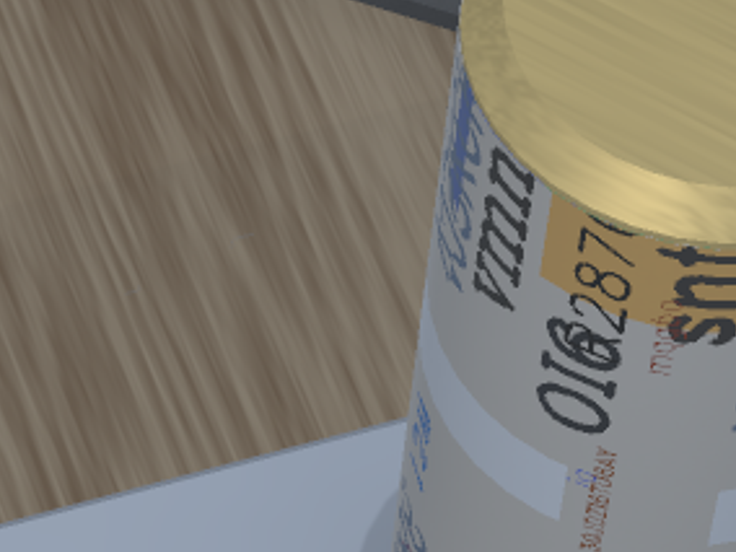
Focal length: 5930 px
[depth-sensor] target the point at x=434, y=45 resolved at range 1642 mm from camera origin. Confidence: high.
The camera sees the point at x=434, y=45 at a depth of 1642 mm.
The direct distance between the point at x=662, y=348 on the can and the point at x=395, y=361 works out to 973 mm.
